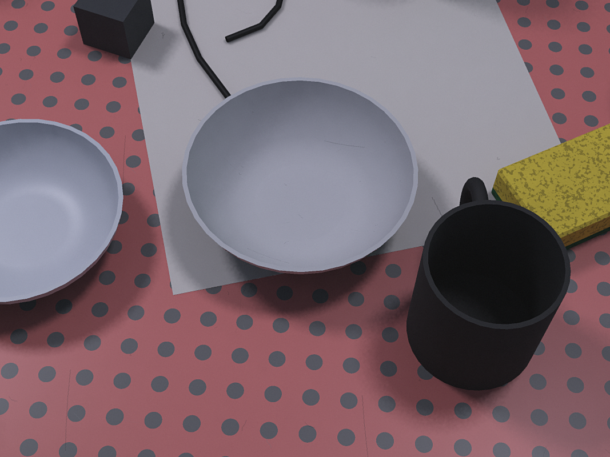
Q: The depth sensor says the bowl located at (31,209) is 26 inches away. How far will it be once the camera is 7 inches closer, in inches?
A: 19 inches
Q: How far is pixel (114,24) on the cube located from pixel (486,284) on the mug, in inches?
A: roughly 13 inches
